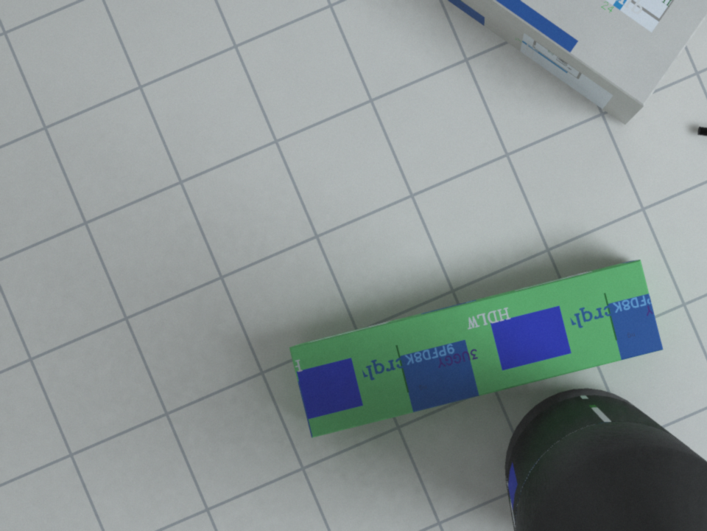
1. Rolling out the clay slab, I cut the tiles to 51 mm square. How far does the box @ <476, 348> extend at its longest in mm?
About 187 mm.
